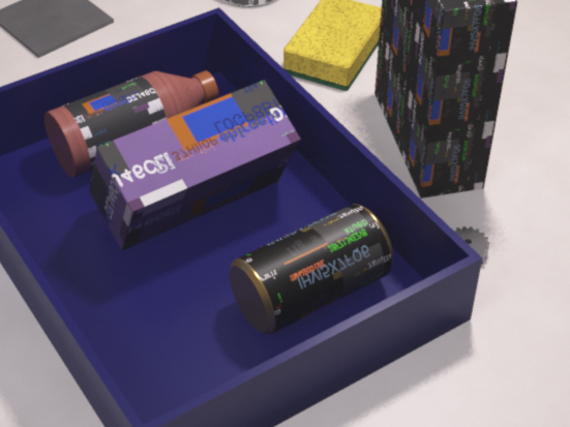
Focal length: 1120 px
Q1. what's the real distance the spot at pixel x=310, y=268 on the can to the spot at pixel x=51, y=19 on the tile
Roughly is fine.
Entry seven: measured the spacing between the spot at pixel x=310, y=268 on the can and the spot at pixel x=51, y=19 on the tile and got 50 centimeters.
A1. 50 centimeters

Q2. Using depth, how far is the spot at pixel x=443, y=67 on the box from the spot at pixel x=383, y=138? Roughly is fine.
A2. 18 centimeters

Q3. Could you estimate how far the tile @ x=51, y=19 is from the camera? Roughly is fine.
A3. 121 centimeters

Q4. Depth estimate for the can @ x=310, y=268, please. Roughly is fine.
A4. 88 centimeters

